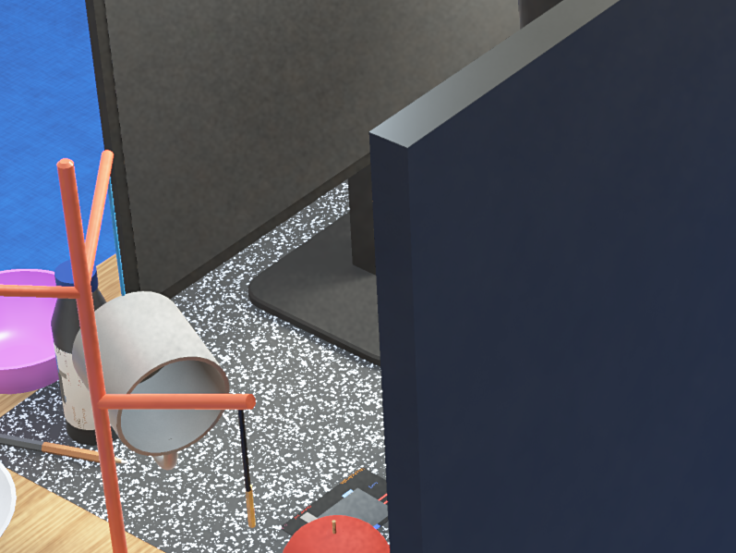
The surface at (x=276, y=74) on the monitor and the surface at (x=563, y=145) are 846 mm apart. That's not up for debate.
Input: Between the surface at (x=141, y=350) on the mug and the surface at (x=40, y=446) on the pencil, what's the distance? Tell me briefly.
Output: Straight line: 291 mm.
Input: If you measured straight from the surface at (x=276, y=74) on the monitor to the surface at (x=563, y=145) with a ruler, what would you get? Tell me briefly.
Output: It's 846 mm, as stated.
